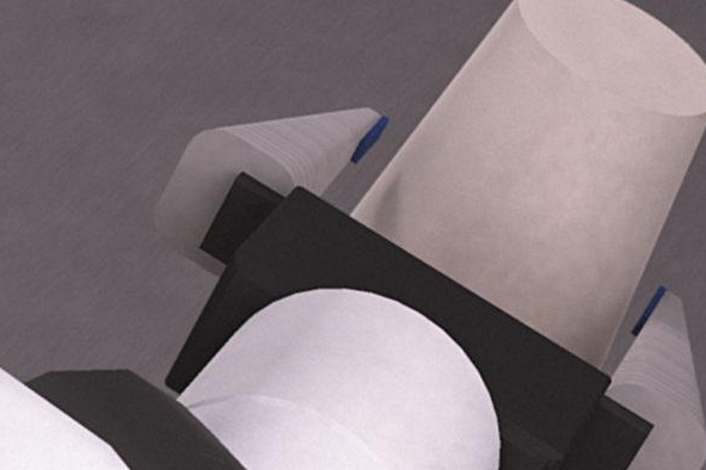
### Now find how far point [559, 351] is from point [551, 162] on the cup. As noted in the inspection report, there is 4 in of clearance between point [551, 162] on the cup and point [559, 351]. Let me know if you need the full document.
4 in.

